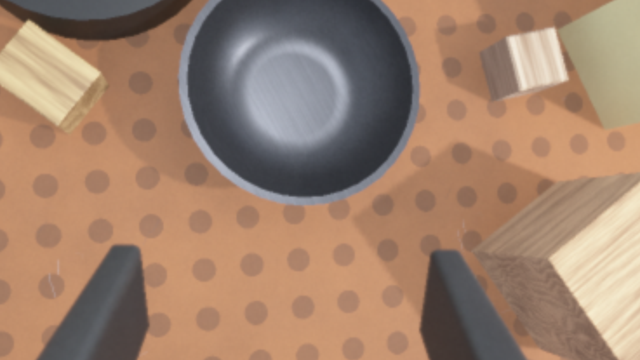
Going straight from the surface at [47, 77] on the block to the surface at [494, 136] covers 0.188 metres.
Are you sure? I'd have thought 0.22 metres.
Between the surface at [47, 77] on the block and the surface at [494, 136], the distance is 0.188 metres.
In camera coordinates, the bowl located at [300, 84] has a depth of 0.231 metres.
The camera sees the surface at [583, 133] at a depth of 0.265 metres.
